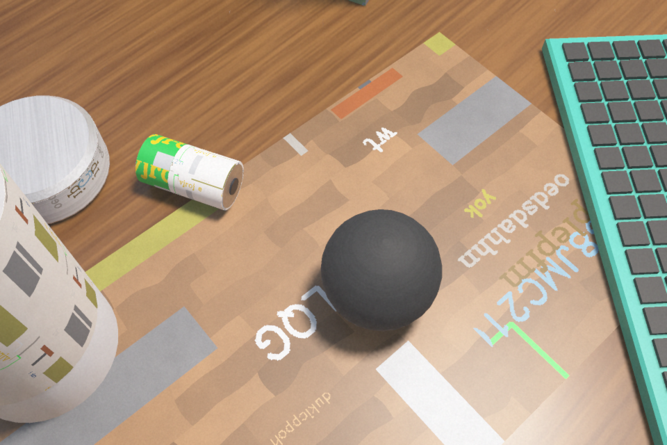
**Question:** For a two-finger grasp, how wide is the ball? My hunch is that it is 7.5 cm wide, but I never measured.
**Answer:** 6.6 cm, roughly.

